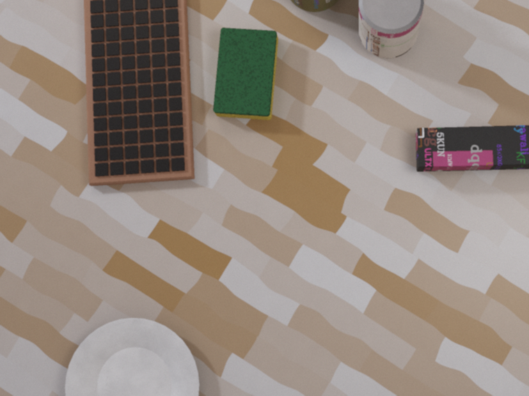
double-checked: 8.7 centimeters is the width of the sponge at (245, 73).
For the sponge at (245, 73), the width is 8.7 centimeters.
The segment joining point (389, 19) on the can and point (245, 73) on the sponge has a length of 23.8 centimeters.
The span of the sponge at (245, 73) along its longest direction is 13.5 centimeters.
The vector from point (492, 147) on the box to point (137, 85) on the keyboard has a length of 53.4 centimeters.
